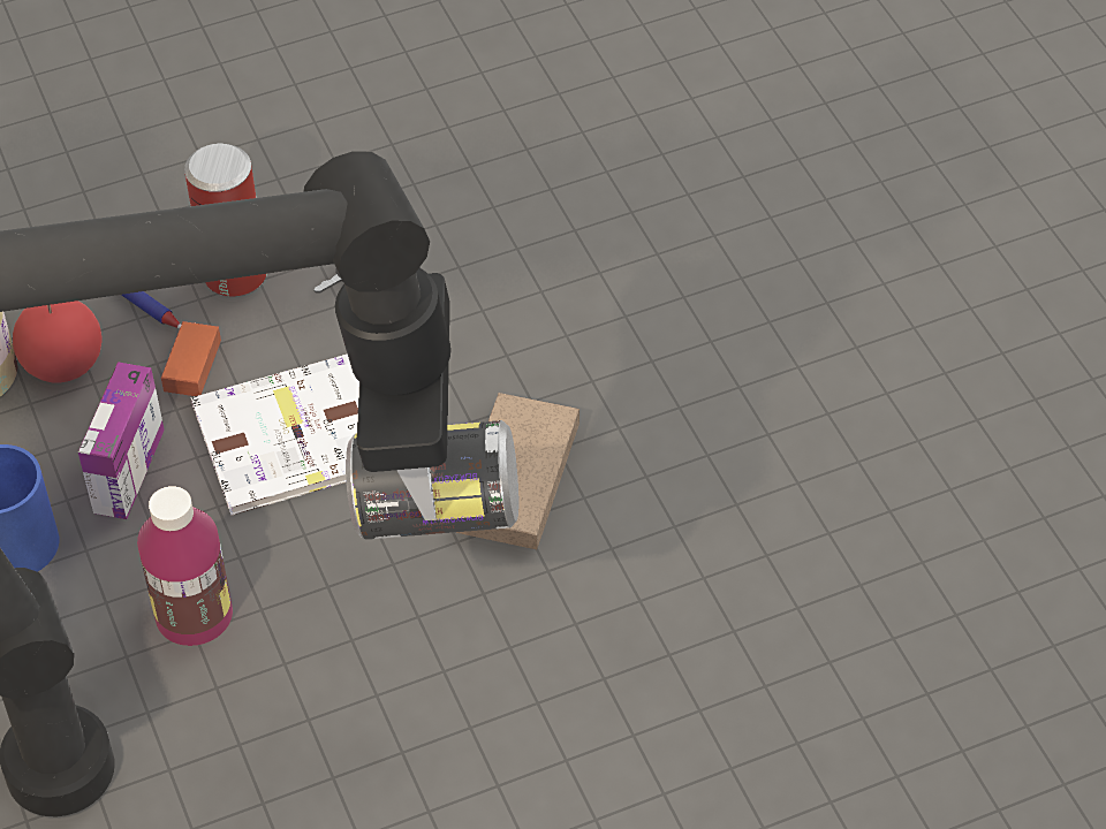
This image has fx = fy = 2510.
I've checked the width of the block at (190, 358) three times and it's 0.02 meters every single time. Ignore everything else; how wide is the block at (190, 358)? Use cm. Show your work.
Actual size = 2.0 cm (your figure)
There's nothing to calculate: the width is 2.0 cm.
